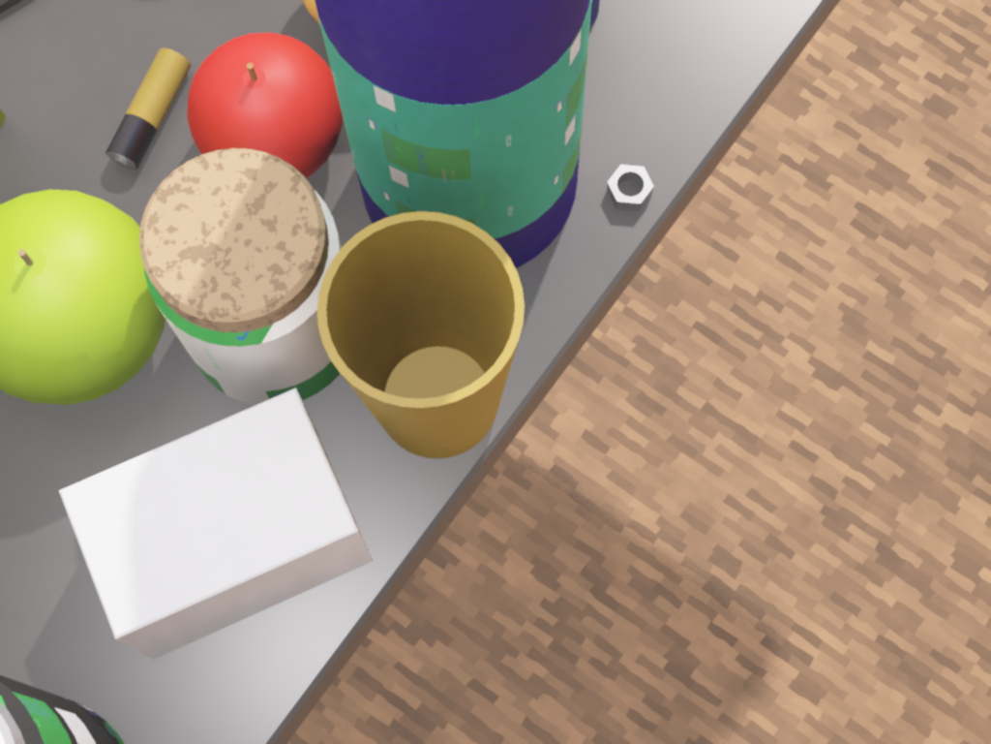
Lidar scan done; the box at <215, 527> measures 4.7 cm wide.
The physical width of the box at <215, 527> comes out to 4.7 cm.
